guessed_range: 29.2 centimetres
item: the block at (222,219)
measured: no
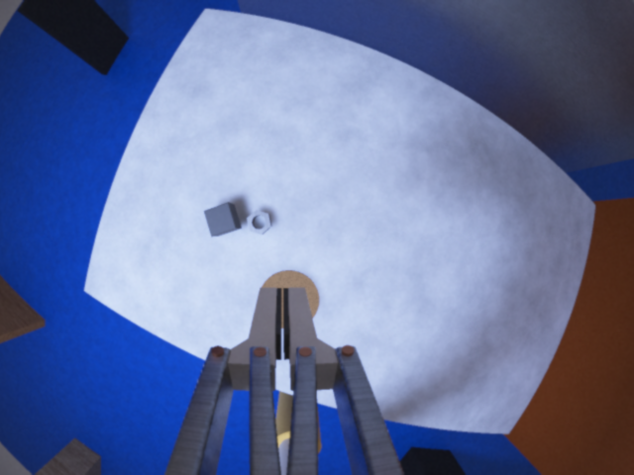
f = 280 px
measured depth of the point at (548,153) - 59 centimetres
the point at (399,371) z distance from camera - 42.7 centimetres
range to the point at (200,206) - 39.8 centimetres
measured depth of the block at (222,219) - 36.3 centimetres
